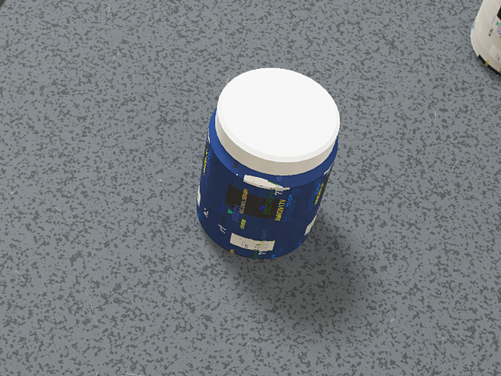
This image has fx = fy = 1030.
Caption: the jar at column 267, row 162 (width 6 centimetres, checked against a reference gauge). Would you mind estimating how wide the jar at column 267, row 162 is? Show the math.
Real span ≈ 6.0 cm (your figure)
There's nothing to calculate: the width is 6.0 cm.
